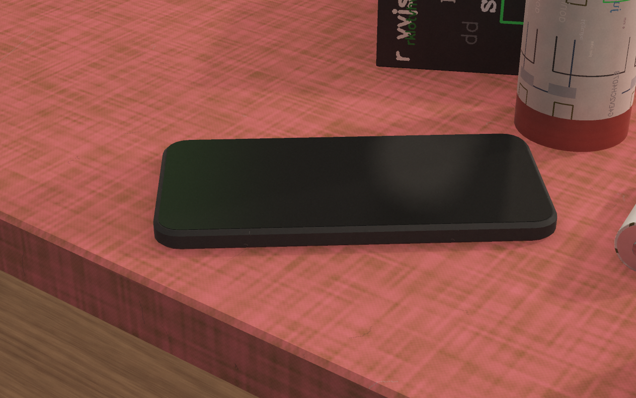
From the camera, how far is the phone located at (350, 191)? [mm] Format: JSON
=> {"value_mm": 446}
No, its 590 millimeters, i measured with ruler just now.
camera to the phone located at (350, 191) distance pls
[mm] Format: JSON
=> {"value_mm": 590}
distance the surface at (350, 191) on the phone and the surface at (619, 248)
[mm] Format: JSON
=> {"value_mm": 136}
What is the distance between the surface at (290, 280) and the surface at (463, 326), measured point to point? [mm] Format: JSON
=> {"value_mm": 84}
